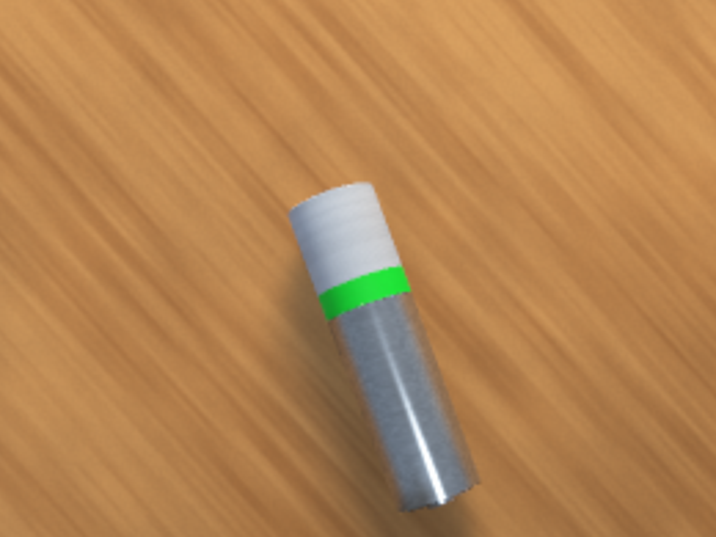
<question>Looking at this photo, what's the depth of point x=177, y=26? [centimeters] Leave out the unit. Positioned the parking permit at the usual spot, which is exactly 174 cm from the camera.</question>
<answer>24.5</answer>
